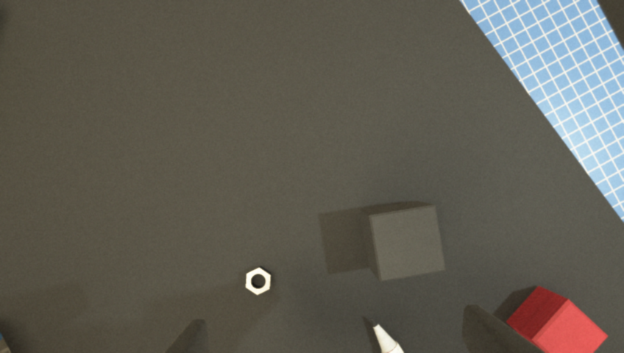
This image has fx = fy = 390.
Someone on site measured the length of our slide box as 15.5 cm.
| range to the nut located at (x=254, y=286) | 21.9 cm |
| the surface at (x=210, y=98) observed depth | 22.4 cm |
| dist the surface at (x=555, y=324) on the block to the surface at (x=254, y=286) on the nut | 15.7 cm |
